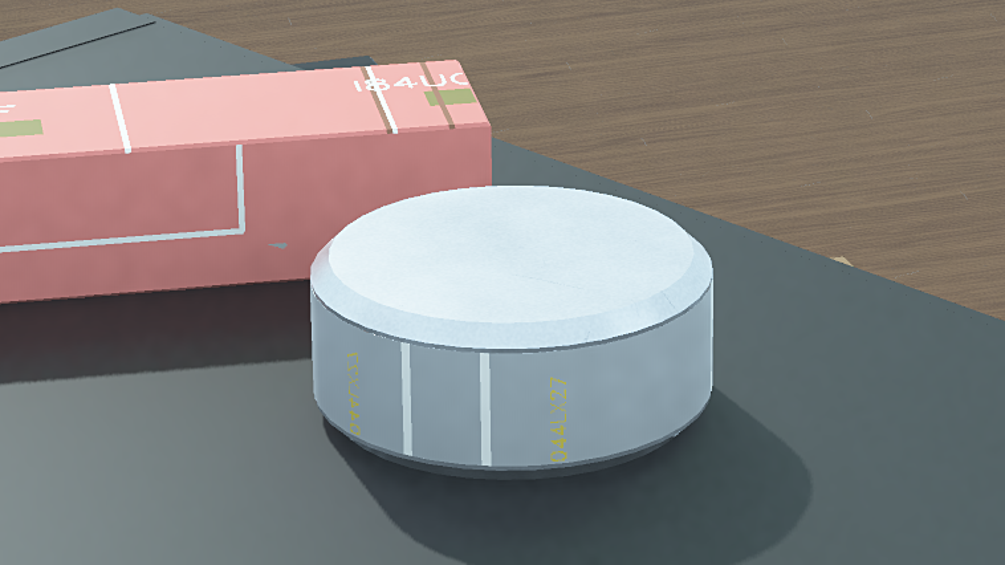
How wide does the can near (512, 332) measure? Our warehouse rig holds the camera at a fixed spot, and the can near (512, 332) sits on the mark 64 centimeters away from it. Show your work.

Depth = 64.0 cm (your figure)
Edge pixels: (312, 332), (712, 332)
Apparent span = 712 - 312 = 400 px
Focal length ≈ 3980 px
Actual span = depth · apparent span / focal length = 64.0 · 400 / 3980 = 6.4 cm
